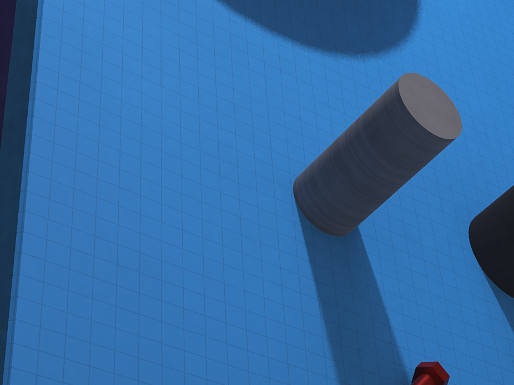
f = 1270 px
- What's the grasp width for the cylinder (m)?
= 0.038
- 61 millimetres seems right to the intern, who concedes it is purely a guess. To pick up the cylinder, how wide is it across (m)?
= 0.038
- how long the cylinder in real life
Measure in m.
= 0.093
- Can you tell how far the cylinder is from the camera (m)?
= 0.599
